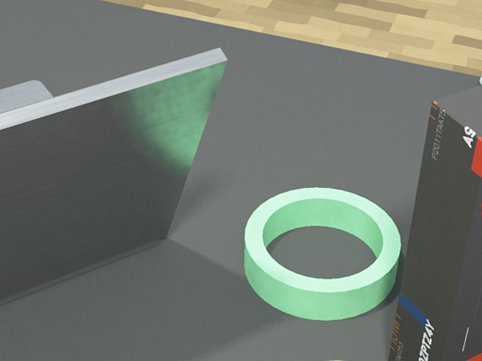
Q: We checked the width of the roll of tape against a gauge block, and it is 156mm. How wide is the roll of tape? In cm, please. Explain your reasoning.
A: True span ≈ 15.6 cm (from the question)
There's nothing to calculate: the width is 15.6 cm.
